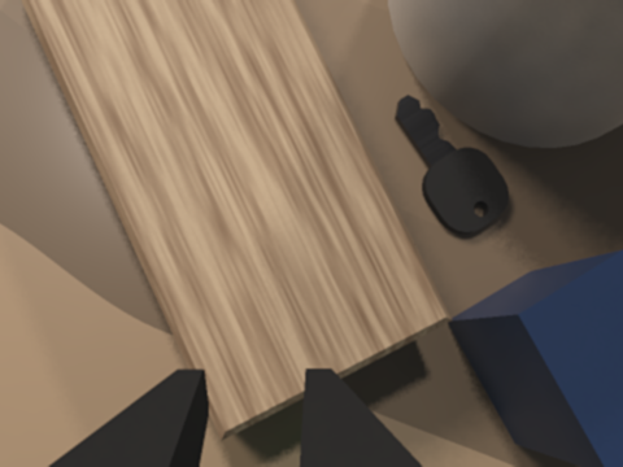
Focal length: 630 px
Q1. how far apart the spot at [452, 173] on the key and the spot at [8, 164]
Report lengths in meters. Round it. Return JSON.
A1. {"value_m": 0.1}

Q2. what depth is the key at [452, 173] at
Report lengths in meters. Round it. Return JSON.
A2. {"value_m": 0.16}

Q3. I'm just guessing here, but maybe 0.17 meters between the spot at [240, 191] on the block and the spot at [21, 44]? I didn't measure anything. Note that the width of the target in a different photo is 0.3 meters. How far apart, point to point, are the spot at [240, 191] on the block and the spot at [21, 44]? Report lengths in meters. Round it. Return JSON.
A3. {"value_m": 0.07}

